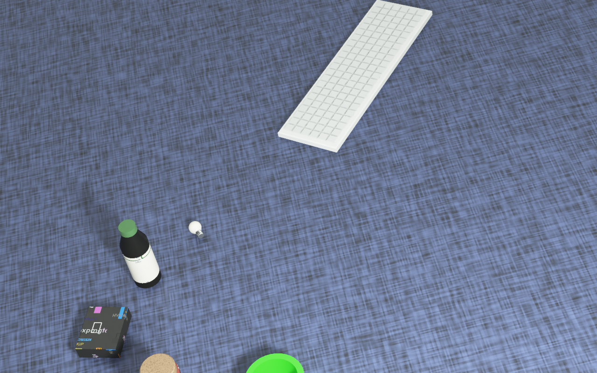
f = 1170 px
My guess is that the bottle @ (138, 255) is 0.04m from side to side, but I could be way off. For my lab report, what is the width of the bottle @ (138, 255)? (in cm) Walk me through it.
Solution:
Depth ≈ 202.3 cm
Edge pixels: (124, 259), (151, 248)
Size in the image = √((151 - 124)² + (259 - 248)²) = 29 px
Physical size = depth × size in the image / focal length = 202.3 × 29 / 1170 = 5.0 cm
